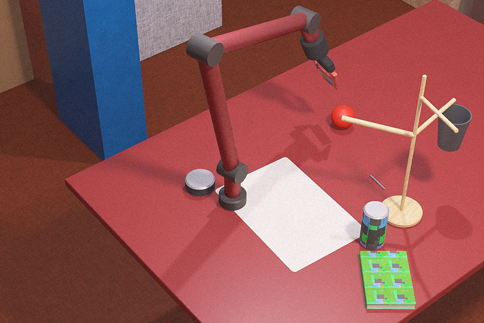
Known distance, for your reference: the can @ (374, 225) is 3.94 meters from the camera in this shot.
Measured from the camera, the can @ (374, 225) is 3.94 meters away.
